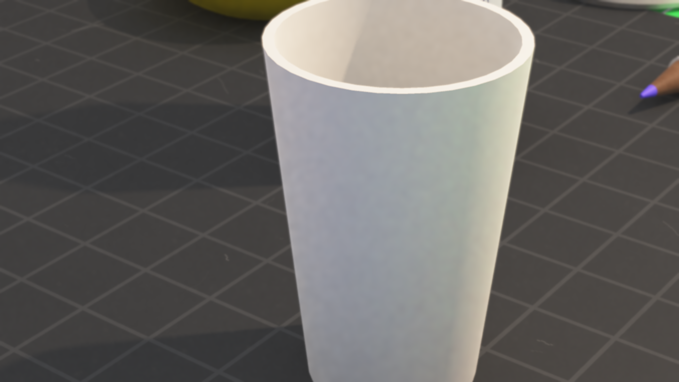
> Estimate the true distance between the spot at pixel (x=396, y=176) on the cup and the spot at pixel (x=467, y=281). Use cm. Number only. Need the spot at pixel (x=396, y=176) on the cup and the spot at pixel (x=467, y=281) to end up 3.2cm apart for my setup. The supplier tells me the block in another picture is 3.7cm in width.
4.4
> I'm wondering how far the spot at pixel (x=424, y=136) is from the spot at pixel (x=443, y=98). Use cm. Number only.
1.1
